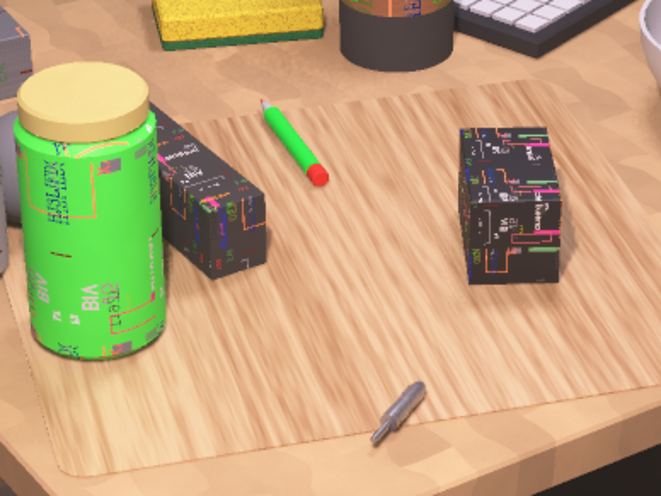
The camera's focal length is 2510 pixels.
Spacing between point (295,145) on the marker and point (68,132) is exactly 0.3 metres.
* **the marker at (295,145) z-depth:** 1.64 metres
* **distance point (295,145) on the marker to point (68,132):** 0.3 metres
